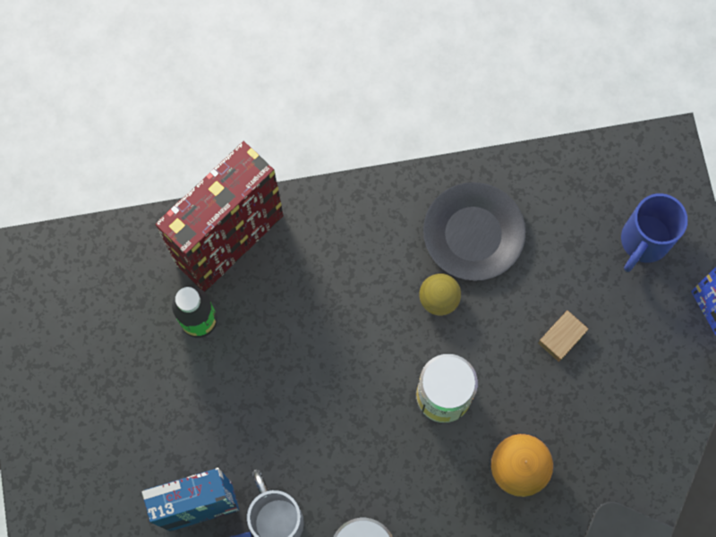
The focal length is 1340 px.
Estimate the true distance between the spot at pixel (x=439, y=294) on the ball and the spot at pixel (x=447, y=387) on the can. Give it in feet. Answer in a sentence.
It comes to 0.5 feet.

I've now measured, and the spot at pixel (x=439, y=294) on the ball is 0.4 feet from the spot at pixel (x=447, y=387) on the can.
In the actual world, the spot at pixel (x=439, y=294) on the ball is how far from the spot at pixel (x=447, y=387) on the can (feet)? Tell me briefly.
Straight line: 0.4 feet.

